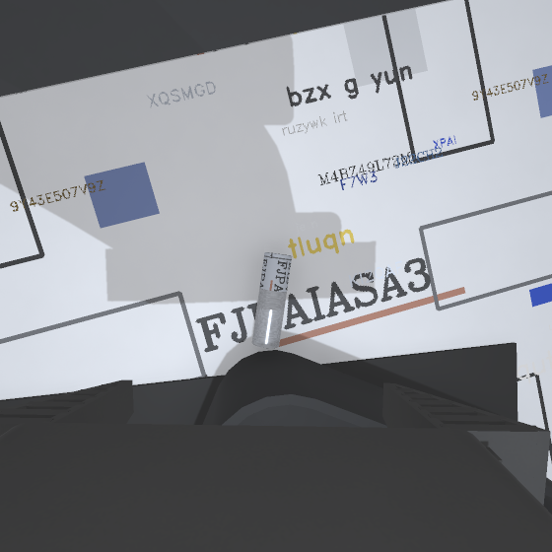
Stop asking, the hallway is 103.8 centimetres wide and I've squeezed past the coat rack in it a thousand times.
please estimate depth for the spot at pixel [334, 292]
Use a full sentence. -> Along the camera's viewing axis, the spot at pixel [334, 292] is 26.8 centimetres out.
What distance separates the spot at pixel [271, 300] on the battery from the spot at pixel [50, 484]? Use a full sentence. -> As the crow flies, the spot at pixel [271, 300] on the battery to the spot at pixel [50, 484] is 18.8 centimetres.
